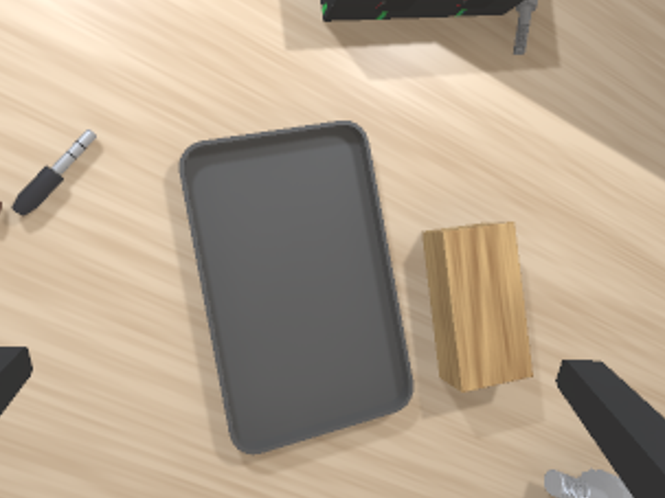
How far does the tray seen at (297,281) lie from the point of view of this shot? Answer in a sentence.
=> The distance between the lens and the tray seen at (297,281) is 27 centimeters.
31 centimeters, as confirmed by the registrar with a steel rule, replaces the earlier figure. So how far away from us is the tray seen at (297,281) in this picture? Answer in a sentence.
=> The range from the camera to the tray seen at (297,281) is 31 centimeters.
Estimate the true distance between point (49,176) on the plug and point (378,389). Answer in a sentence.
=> From point (49,176) on the plug to point (378,389) it is 27 centimeters.
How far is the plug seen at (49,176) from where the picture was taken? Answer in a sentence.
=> The distance between the lens and the plug seen at (49,176) is 25 centimeters.
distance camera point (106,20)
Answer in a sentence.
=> The distance between the lens and point (106,20) is 27 centimeters.
